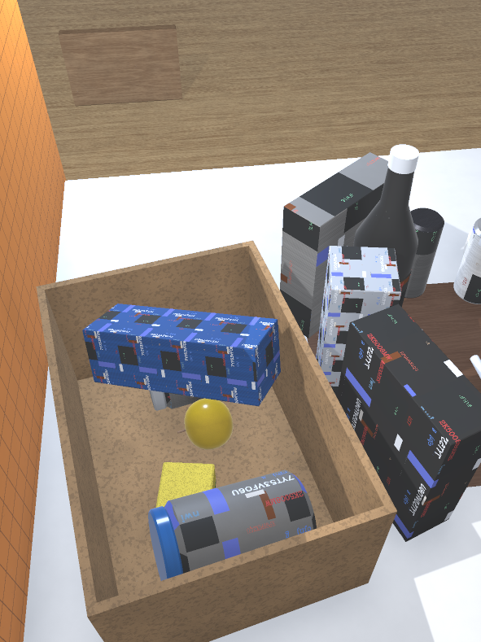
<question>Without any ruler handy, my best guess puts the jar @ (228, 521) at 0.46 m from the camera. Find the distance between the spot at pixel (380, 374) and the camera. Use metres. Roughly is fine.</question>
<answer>0.58 m.</answer>
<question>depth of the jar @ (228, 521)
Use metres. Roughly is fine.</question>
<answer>0.54 m.</answer>
